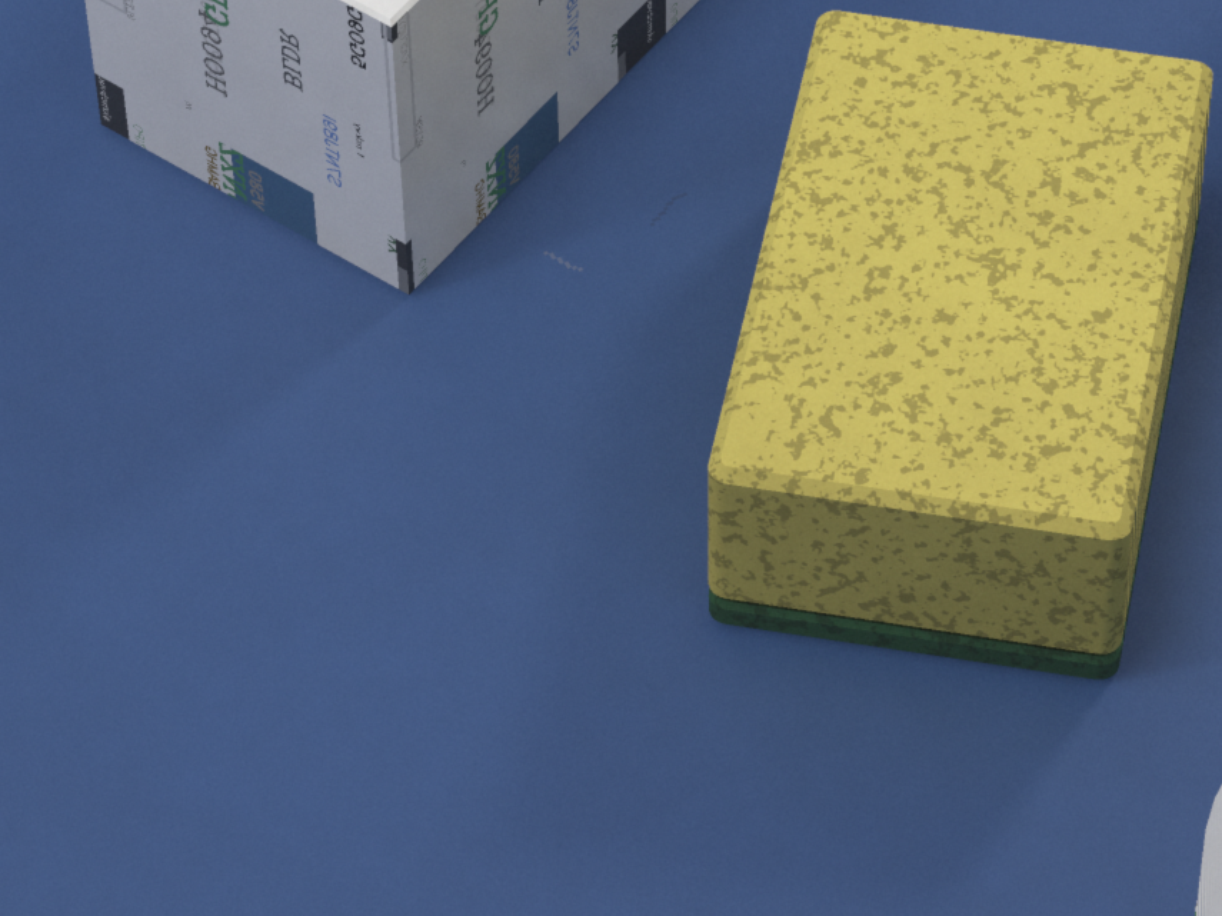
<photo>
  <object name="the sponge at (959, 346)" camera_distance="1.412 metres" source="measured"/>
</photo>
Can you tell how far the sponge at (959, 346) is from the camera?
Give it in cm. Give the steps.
Depth = 141.2 cm (from the question)
So the depth is 141.2 cm.
